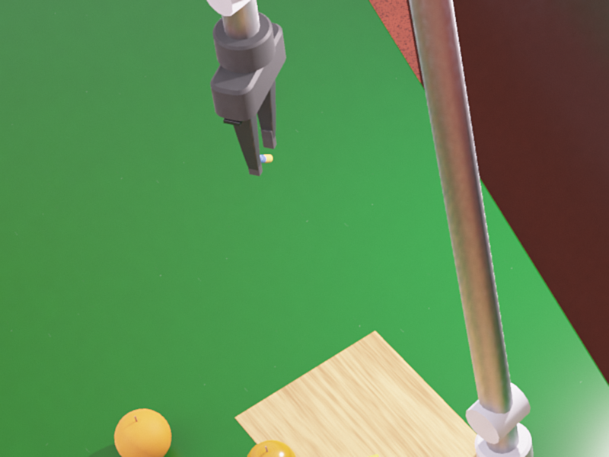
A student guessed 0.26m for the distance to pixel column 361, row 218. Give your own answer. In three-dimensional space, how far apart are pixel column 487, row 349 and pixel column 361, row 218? 0.57m.
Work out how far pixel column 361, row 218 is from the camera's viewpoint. 2.73m.
